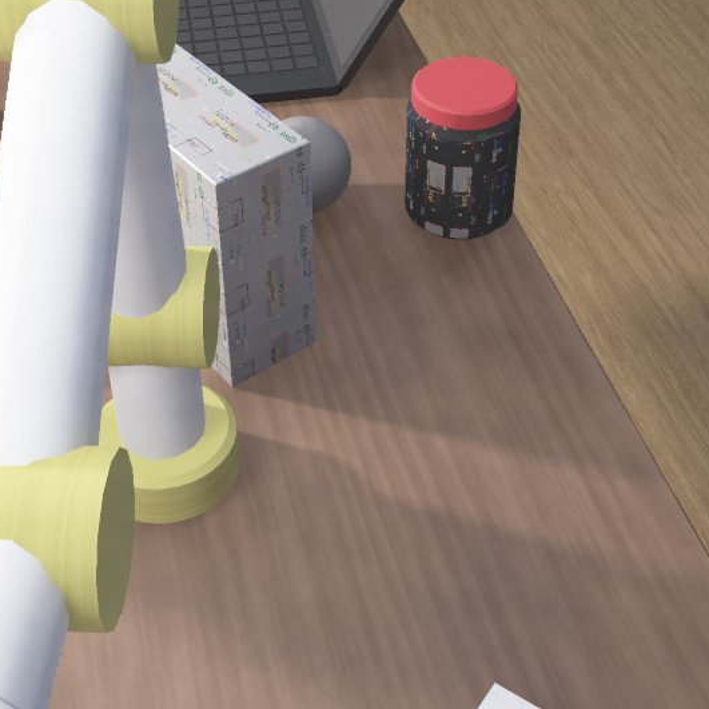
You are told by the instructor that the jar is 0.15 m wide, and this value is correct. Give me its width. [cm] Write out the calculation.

True span ≈ 15.0 cm (as stated)
No estimate is needed, so the answer is 15.0 cm.
